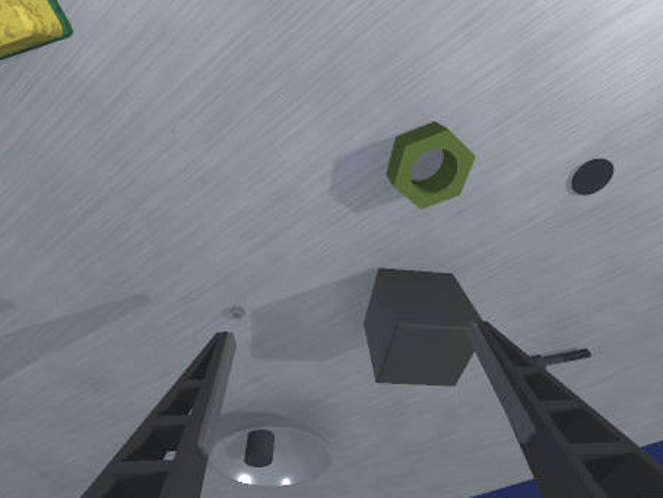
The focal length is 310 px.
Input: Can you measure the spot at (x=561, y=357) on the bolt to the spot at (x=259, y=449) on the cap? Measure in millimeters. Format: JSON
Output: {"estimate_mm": 293}
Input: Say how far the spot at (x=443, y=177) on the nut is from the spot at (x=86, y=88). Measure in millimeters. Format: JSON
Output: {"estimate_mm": 194}
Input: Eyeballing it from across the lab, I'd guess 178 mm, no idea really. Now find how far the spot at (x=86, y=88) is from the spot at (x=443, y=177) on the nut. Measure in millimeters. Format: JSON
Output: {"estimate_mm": 194}
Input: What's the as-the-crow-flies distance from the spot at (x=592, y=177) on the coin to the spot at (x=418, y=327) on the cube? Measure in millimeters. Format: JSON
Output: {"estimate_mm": 142}
